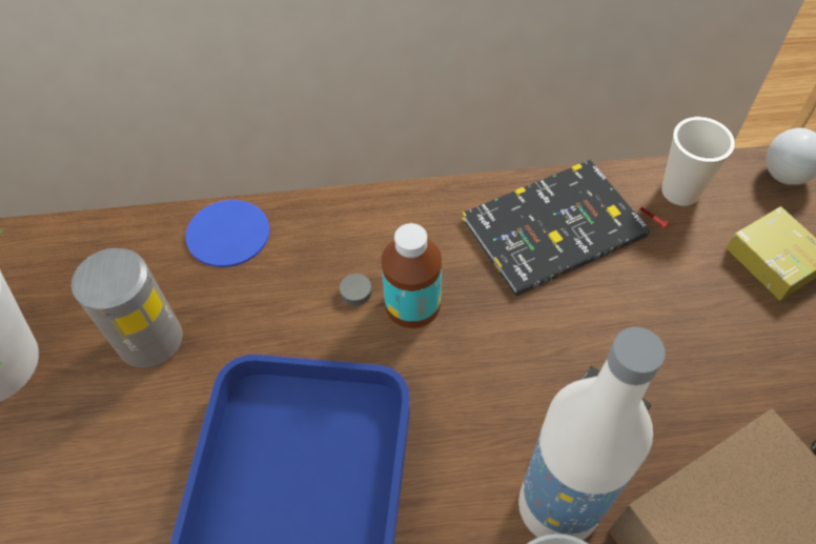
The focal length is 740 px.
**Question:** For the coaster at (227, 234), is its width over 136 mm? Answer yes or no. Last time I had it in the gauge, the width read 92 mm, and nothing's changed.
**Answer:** No.

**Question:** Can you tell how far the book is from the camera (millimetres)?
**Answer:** 840 mm.

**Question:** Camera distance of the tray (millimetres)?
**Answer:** 677 mm from the camera.

